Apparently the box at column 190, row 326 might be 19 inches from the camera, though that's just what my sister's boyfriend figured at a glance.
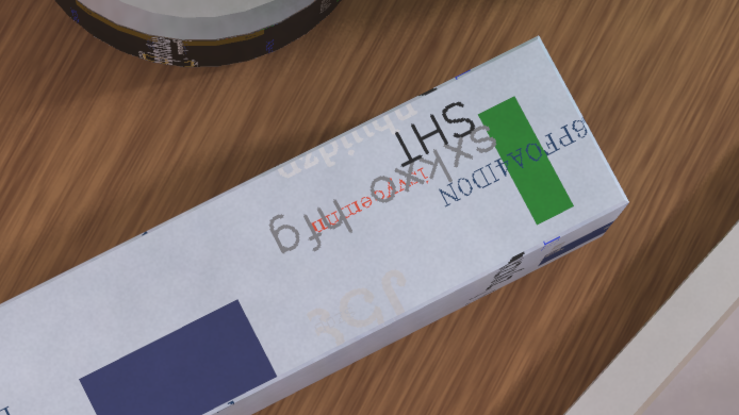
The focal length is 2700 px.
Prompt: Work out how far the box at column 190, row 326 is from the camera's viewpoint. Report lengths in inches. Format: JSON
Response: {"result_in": 22.2}

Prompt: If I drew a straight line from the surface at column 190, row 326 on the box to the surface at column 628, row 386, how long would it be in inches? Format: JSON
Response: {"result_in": 4}

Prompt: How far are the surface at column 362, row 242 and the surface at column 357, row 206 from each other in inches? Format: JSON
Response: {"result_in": 0.3}

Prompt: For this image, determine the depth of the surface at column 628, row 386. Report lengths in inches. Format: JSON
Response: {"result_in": 23.5}

